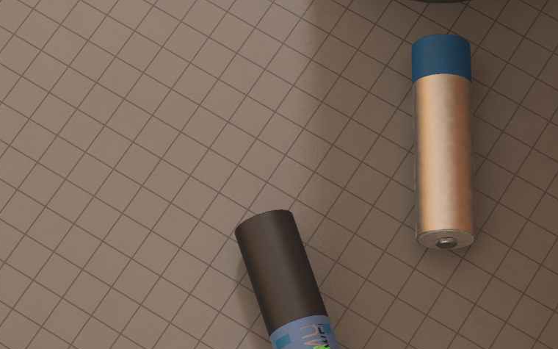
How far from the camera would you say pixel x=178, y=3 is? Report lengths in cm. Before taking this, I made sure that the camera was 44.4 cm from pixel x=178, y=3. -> 44.4 cm
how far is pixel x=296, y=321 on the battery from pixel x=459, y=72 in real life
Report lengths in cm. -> ~7.3 cm
